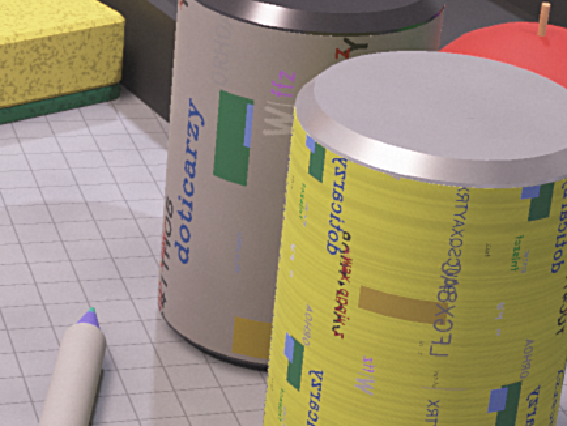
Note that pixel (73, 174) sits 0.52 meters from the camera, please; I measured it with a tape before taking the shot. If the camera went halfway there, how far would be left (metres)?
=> 0.26 meters
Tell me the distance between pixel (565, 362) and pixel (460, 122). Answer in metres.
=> around 0.054 meters
